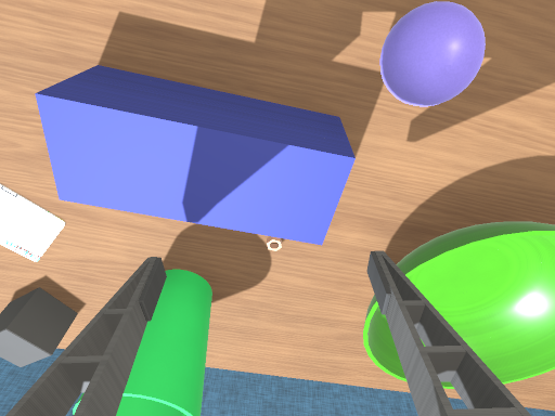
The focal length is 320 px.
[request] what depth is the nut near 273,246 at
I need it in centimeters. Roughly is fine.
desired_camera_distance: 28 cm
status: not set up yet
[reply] about 22 cm
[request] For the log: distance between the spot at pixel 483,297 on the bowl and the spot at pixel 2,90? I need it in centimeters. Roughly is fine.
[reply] about 34 cm
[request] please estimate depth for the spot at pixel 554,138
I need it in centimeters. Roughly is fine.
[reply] about 18 cm
